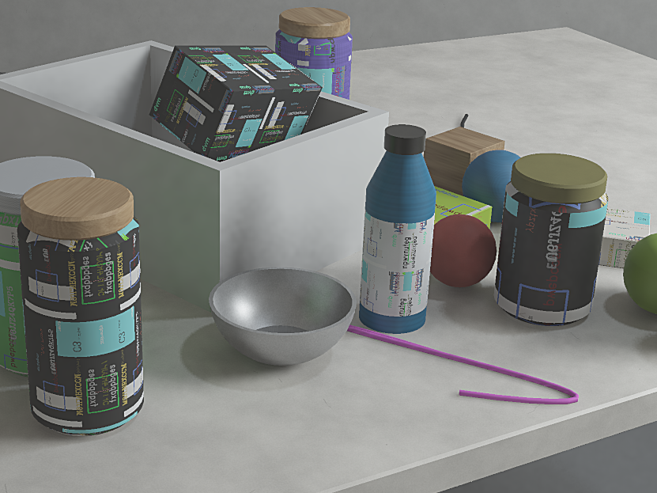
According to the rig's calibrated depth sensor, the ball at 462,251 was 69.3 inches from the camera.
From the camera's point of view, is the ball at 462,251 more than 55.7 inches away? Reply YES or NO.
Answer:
YES
